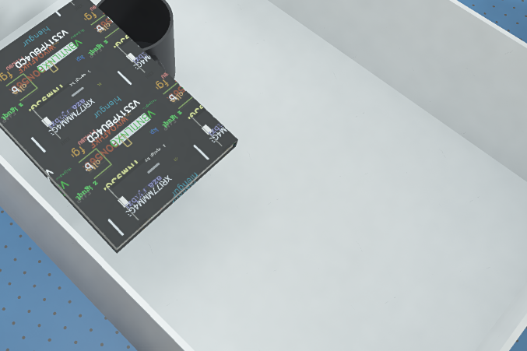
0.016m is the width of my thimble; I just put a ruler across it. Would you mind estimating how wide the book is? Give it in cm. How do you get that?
Depth ≈ 69.5 cm
Edge pixels: (38, 167), (154, 60)
Span in the image = √((154 - 38)² + (167 - 60)²) = 158 px
Focal length ≈ 750 px
True span = depth · span in the image / focal length = 69.5 · 158 / 750 = 14.6 cm
